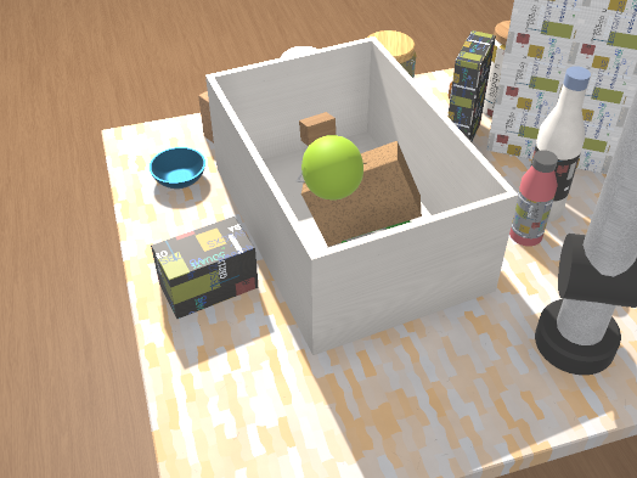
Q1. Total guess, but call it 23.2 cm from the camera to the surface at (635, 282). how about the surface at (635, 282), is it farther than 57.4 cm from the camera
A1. yep

